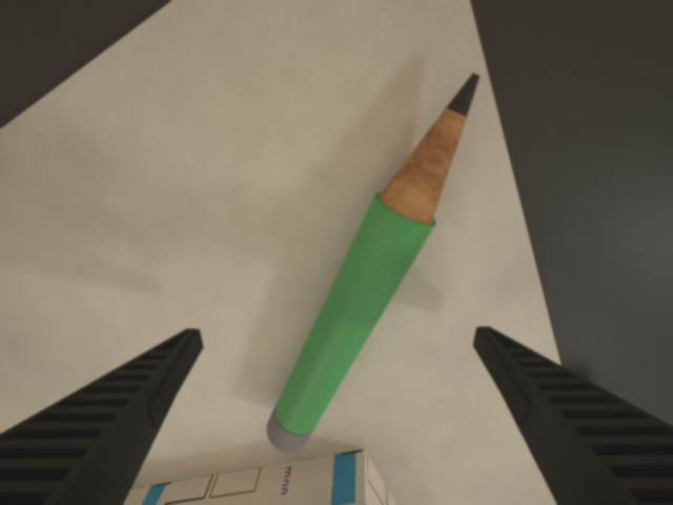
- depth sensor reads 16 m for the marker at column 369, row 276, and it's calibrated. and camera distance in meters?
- I think there's been a mix-up: it looks like 0.089 m, not 16 m.
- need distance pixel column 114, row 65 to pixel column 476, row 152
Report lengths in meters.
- 0.103 m
